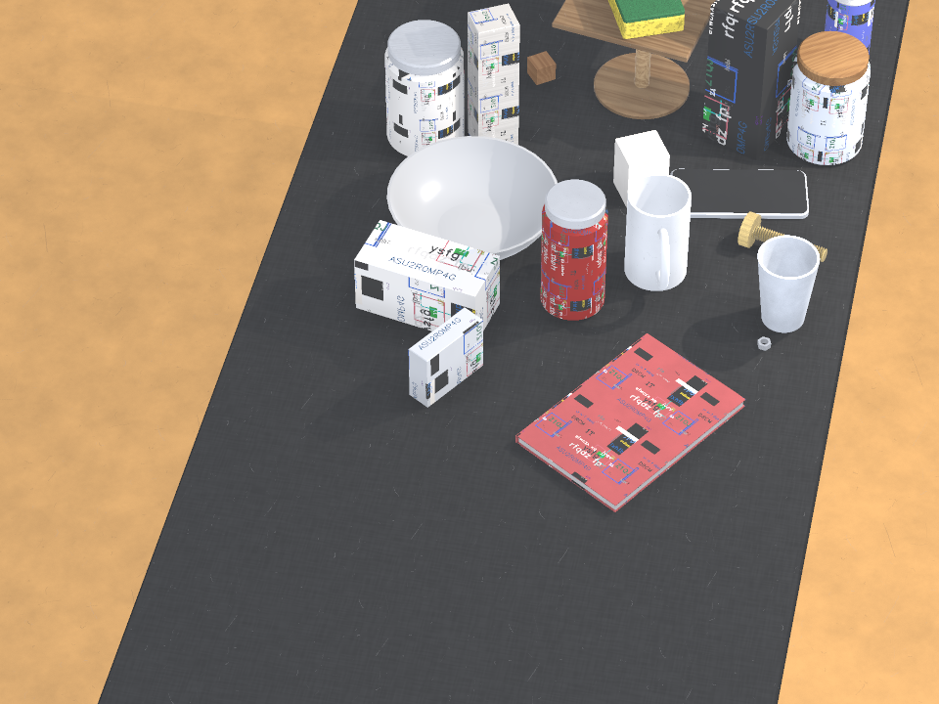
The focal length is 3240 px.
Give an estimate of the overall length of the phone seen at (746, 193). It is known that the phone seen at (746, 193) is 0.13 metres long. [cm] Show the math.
Physical span = 13.0 cm (your figure)
Answer: 13.0 cm
